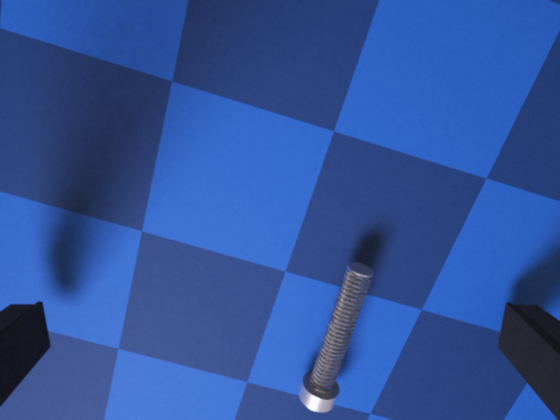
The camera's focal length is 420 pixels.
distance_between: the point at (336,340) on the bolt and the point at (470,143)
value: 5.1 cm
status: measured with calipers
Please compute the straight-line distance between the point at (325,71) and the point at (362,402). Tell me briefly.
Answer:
8.3 cm
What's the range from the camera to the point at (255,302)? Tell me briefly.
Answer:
It's 10 cm away.
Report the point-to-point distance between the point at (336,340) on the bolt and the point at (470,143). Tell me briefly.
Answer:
According to the information above, 5.1 cm.
